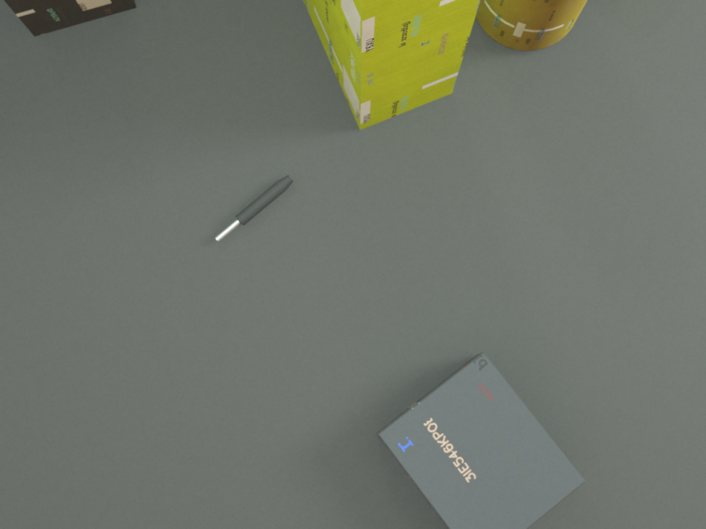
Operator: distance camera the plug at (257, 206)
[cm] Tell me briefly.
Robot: About 50.2 cm from the camera.
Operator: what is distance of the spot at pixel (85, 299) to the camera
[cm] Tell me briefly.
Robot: Looks like 50 cm.
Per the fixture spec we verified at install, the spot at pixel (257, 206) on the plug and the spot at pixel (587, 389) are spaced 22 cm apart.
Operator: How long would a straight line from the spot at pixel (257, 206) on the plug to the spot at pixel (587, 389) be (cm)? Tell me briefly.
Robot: 22 cm
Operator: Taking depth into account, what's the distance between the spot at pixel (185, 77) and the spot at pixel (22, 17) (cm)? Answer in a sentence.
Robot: I get 10 cm.
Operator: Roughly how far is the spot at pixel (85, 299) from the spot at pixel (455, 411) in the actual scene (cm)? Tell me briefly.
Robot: Straight line: 22.5 cm.
